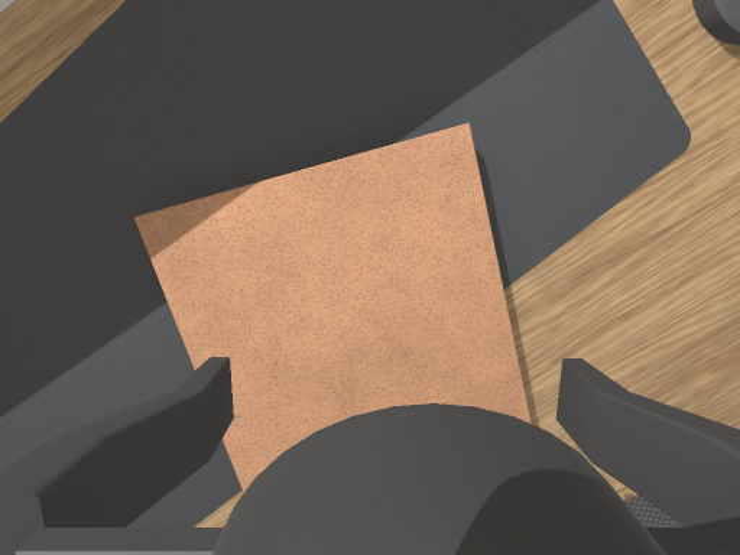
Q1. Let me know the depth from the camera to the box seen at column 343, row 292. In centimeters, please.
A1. Roughly 32.3 centimetres.

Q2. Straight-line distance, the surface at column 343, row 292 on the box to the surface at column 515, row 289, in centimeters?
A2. Roughly 14.6 centimetres.

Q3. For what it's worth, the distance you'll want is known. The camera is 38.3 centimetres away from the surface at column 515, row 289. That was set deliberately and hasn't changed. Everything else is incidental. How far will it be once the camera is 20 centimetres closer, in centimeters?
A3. 18.3 centimetres.

